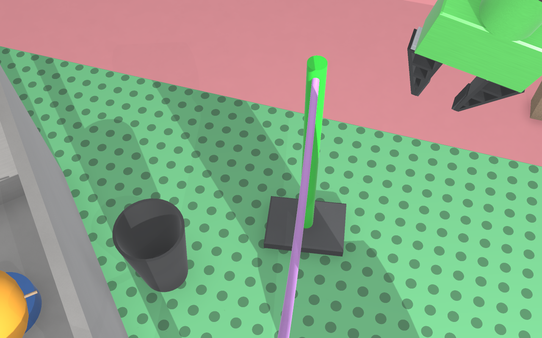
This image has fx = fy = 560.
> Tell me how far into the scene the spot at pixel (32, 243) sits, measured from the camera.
630 mm, roughly.
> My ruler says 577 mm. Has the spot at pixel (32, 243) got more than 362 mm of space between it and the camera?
yes
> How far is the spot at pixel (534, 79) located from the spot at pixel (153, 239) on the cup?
It comes to 361 mm.
